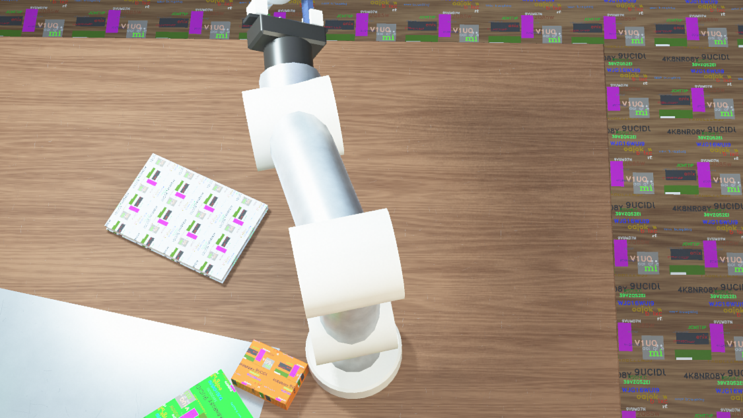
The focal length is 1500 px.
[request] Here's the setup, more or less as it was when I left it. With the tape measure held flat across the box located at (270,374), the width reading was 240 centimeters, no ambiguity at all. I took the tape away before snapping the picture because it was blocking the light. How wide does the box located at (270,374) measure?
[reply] I think there's been a mix-up: it looks like 10 centimeters, not 240 centimeters.
